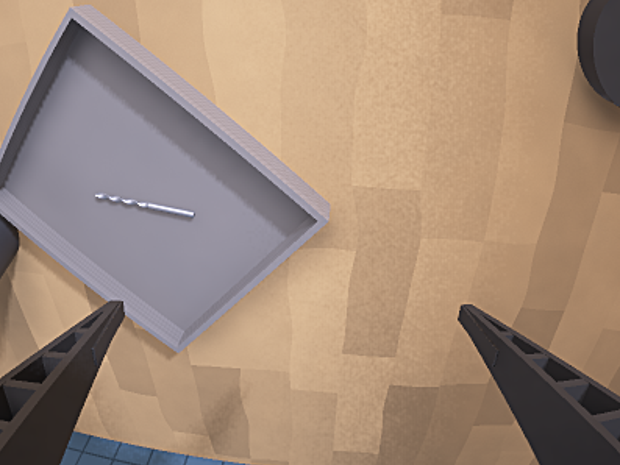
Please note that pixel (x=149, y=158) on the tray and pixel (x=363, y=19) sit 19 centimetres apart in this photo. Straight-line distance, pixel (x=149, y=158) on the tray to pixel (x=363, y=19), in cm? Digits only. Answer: 19
